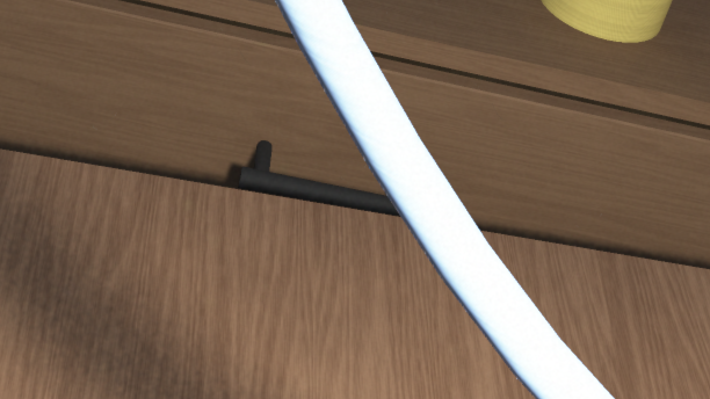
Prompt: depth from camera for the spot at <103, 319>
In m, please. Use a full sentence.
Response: The camera sees the spot at <103, 319> at a depth of 0.537 m.

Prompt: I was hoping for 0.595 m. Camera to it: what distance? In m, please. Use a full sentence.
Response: Relative to the camera, the spot at <103, 319> sits at a depth of 0.537 m.

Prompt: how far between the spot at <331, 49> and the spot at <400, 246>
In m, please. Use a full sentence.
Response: The distance from the spot at <331, 49> to the spot at <400, 246> is 0.385 m.

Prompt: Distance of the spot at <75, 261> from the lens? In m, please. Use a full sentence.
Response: The camera is separated from the spot at <75, 261> by 0.558 m.

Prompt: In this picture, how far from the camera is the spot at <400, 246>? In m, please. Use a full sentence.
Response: The distance between the lens and the spot at <400, 246> is 0.611 m.

